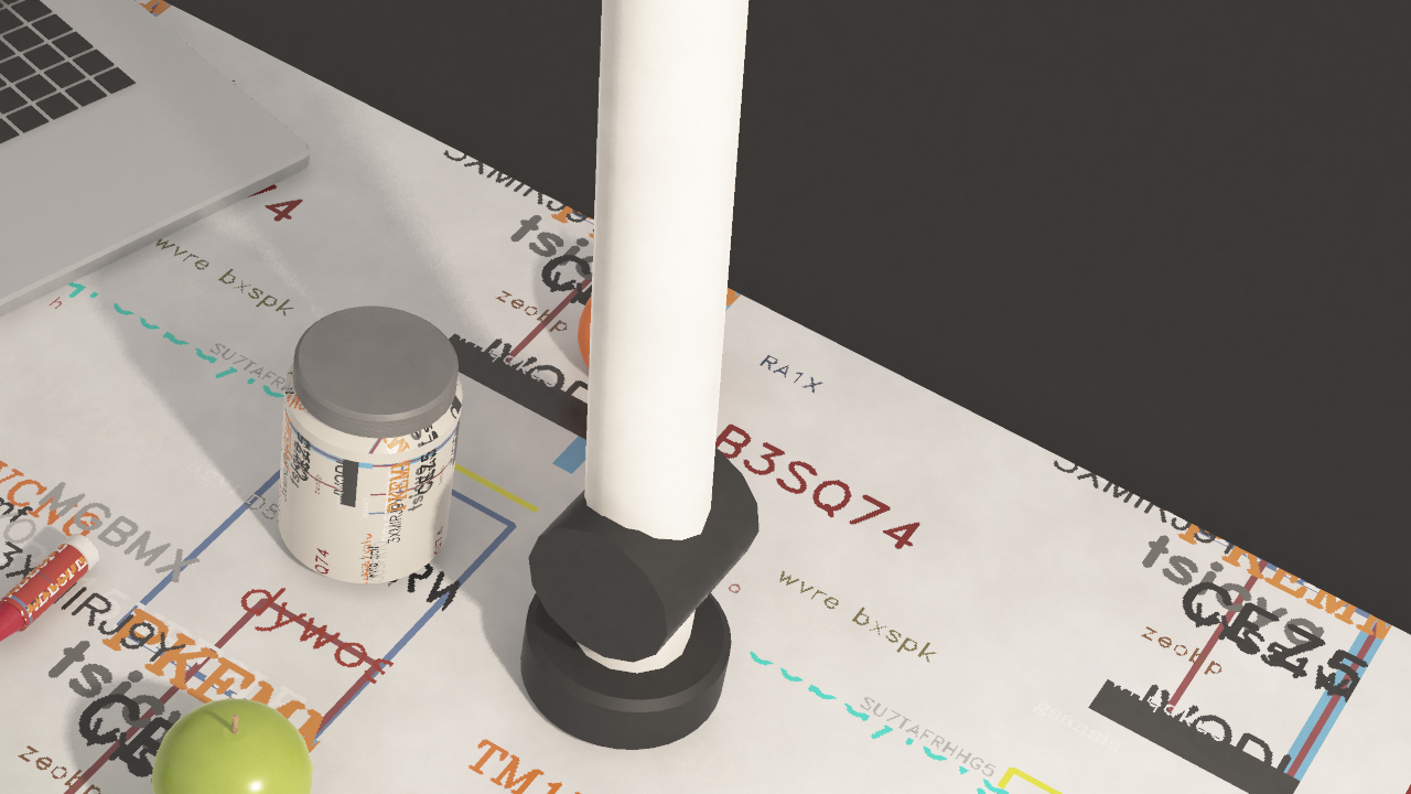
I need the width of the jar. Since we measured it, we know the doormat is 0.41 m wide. 0.08 m wide.
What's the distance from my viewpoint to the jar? The depth is 1.34 m.
